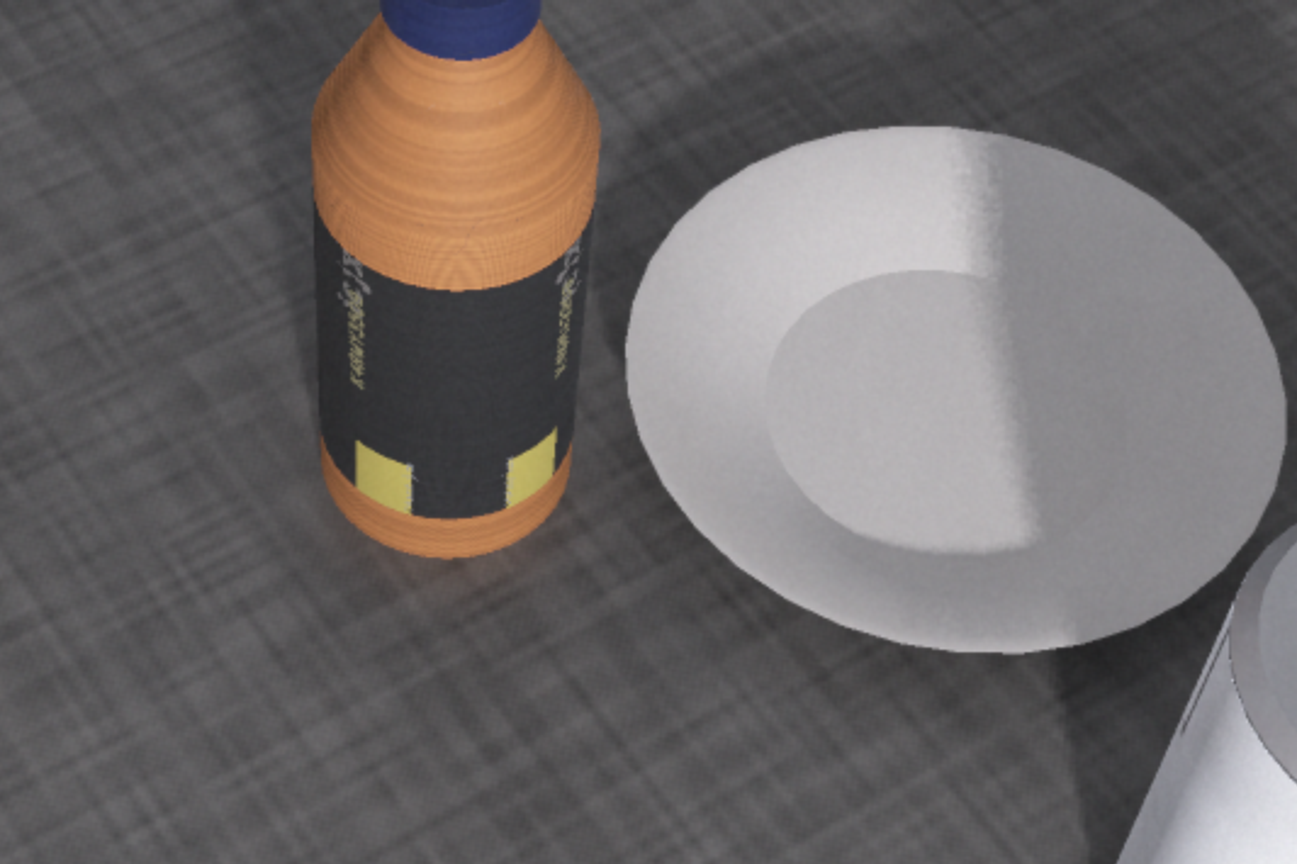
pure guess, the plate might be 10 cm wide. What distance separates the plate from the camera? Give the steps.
Physical size ~ 14.9 cm
Opposite edges: (629, 389), (1283, 389)
Apparent size = 1283 - 629 = 654 px
Focal length ~ 2880 px
Distance = focal length * physical size / apparent size = 2880 * 14.9 / 654 = 65.6 cm
